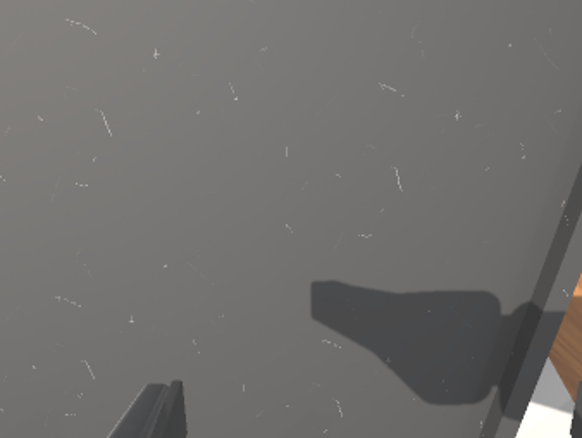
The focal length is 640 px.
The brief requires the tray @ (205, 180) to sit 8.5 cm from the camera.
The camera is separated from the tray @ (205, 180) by 15.8 cm.
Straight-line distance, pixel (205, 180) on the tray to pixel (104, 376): 6.6 cm.
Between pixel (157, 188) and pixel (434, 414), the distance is 10.1 cm.
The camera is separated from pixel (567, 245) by 15.1 cm.
